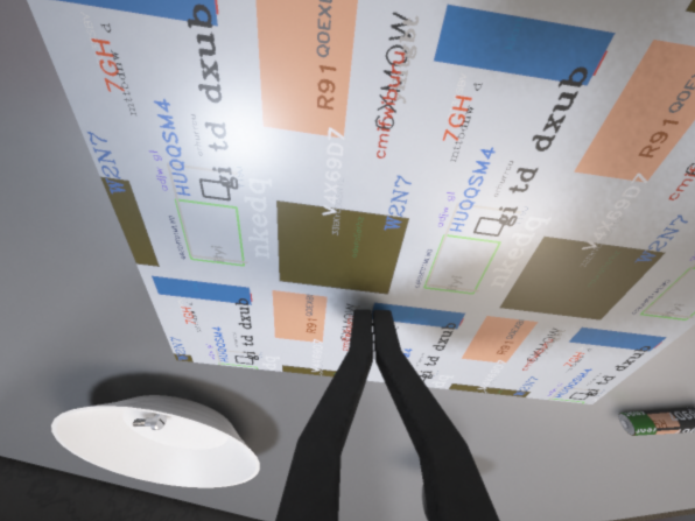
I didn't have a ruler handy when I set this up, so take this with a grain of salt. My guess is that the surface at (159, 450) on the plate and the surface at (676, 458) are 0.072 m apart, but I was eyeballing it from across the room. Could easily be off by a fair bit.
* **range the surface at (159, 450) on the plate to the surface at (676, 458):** 0.478 m
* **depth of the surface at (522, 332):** 0.148 m
